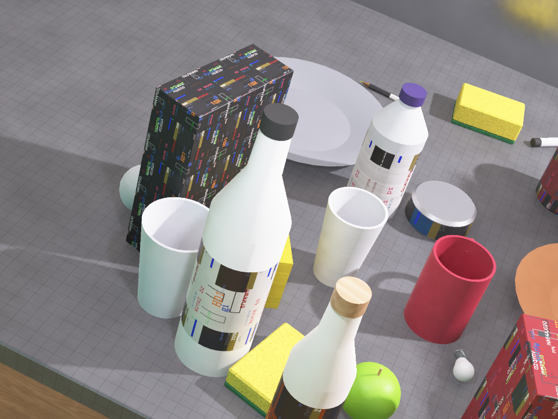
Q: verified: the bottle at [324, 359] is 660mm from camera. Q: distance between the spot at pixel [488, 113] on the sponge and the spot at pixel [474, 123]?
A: 20mm
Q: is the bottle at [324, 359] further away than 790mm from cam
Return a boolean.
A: false
